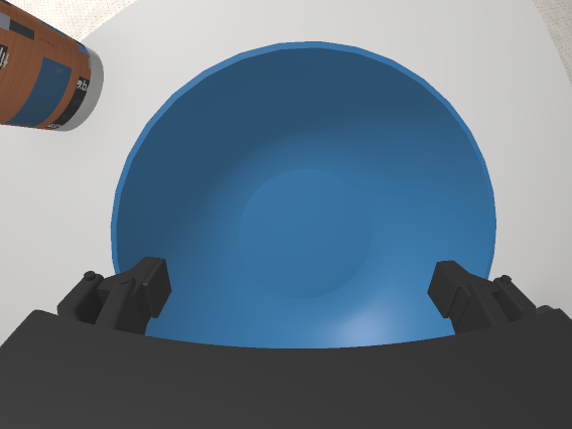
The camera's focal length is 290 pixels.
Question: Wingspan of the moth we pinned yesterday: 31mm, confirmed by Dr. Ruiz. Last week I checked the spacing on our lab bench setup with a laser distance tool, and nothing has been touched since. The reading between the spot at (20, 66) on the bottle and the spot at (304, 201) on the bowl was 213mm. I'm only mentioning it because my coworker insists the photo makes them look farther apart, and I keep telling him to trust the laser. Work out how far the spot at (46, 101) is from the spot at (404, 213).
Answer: 270mm

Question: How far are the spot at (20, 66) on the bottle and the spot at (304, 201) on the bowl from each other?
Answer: 213mm

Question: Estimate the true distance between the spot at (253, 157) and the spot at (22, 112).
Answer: 169mm

